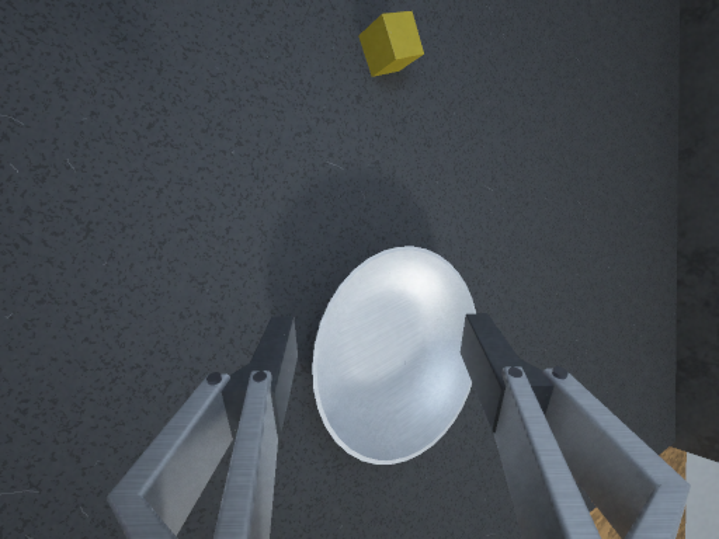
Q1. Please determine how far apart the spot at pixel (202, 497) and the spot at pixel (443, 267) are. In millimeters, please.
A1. 231 millimetres

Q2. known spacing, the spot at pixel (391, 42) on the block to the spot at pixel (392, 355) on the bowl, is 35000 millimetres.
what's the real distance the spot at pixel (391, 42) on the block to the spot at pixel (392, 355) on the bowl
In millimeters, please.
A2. That 35000 millimetres doesn't fit this picture. I'd estimate 241 millimetres.

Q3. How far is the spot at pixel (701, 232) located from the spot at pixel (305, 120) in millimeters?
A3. 775 millimetres

